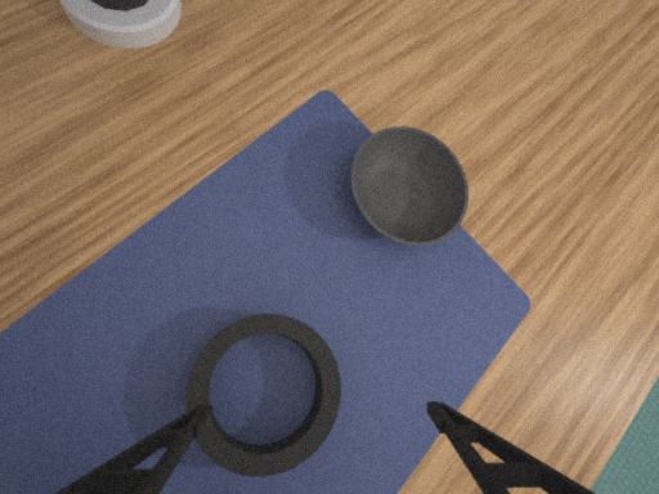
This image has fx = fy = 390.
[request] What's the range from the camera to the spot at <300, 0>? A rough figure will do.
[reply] about 36 cm
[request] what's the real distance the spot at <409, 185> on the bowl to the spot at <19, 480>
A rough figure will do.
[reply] about 34 cm
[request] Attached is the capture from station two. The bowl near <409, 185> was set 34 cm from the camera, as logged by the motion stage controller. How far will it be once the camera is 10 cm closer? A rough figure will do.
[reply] 24 cm
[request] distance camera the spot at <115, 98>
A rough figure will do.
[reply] about 30 cm
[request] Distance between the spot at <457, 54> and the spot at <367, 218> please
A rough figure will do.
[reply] about 22 cm
